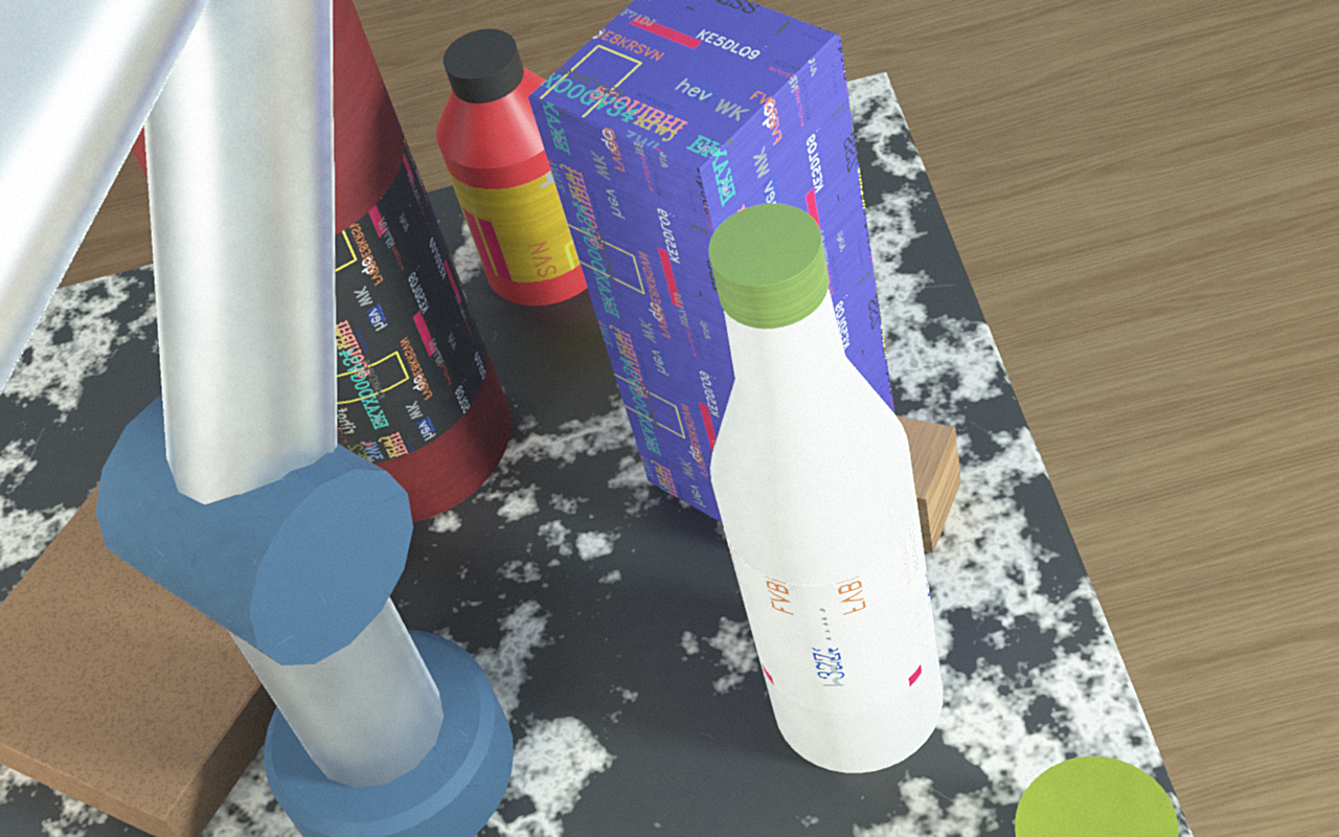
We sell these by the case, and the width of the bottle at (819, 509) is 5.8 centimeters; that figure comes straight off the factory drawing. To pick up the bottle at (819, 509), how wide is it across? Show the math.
Physical size: about 5.8 cm (from the question)
There's nothing to calculate: the width is 5.8 cm.
